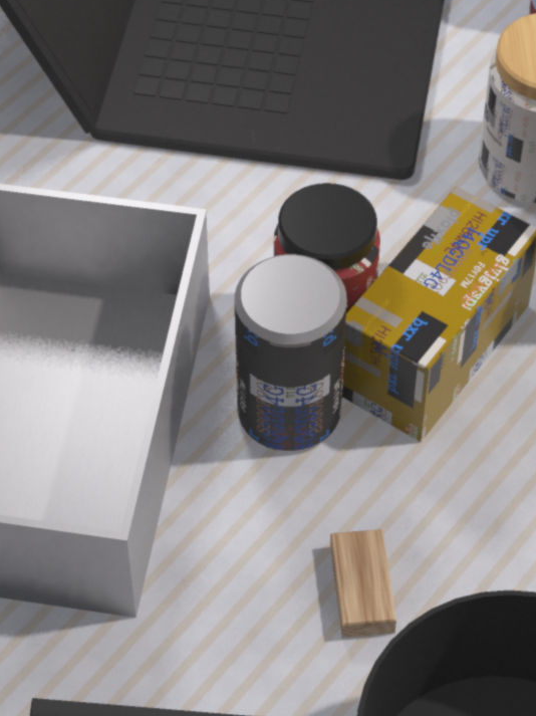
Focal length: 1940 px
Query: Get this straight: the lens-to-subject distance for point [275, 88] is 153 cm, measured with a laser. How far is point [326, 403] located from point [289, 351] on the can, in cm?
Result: 7.7 cm
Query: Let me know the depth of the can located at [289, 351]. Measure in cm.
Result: 124.7 cm
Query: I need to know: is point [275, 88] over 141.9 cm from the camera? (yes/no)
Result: Yes
